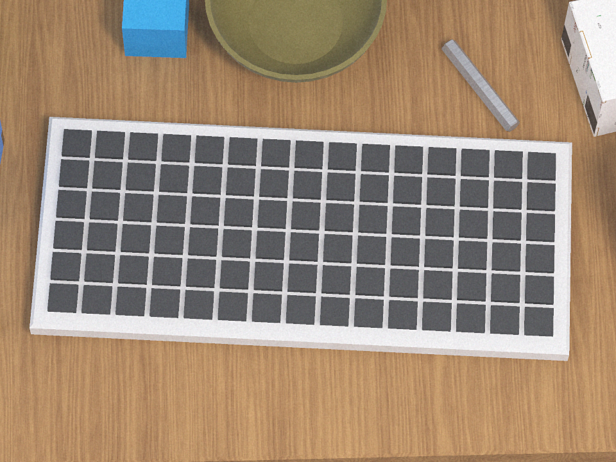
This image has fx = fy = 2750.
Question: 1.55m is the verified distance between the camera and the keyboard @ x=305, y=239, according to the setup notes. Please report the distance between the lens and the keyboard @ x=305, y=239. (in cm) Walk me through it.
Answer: Distance = 155.0 cm, as given
No estimate is needed, so the answer is 155.0 cm.
